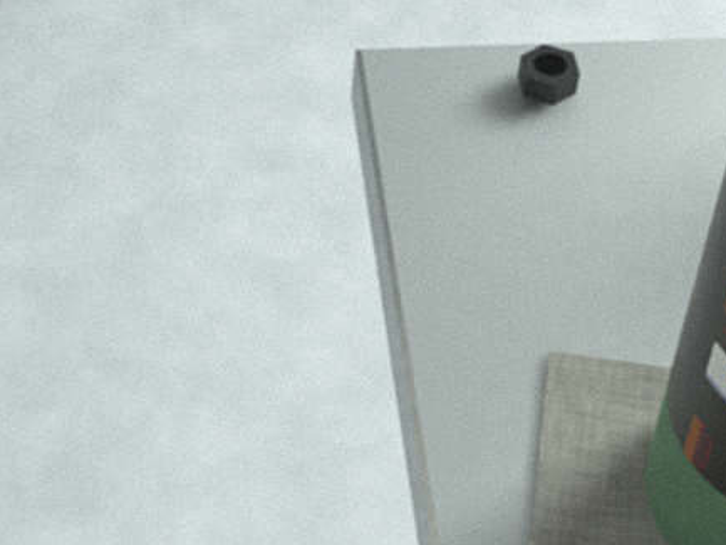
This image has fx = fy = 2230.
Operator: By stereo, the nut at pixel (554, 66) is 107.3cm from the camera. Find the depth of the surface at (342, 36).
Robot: 283.5cm
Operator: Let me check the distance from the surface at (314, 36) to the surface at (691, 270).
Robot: 186.7cm
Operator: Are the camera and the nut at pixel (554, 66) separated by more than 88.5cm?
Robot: Yep
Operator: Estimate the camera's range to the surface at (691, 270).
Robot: 99.9cm
